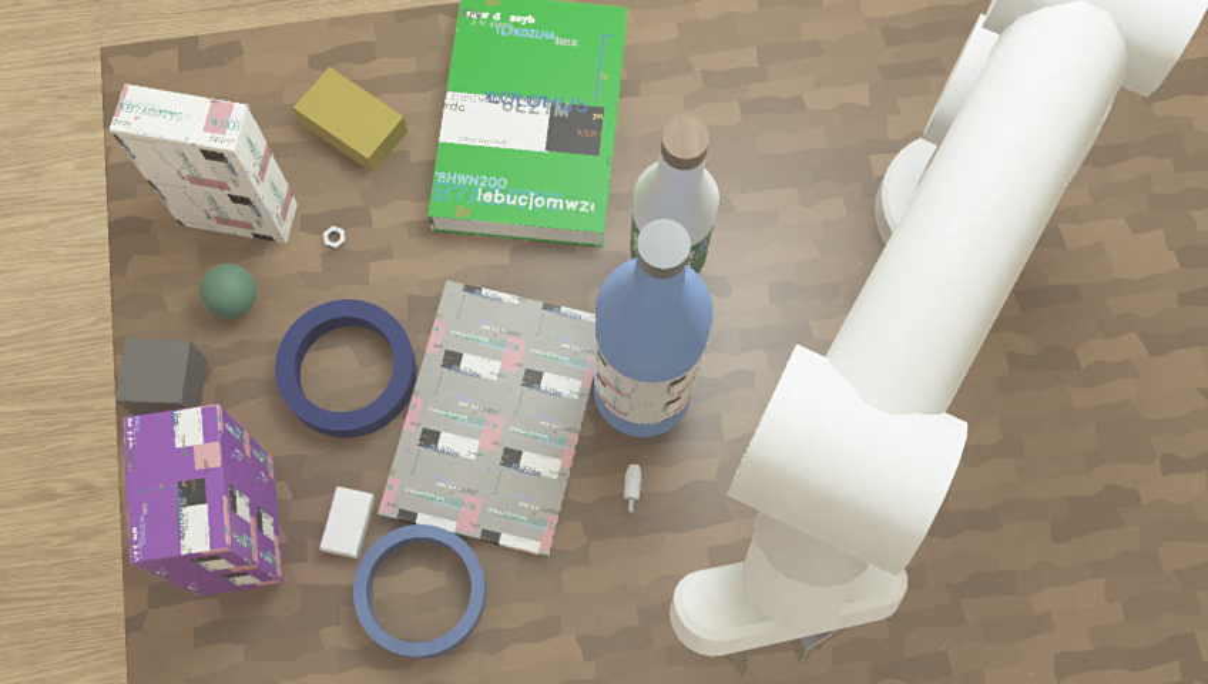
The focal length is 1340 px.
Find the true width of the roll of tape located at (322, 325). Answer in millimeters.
103 mm

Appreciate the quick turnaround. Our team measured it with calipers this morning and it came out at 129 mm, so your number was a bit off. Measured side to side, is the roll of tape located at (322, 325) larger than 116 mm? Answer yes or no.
Yes

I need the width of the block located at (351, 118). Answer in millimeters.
63 mm

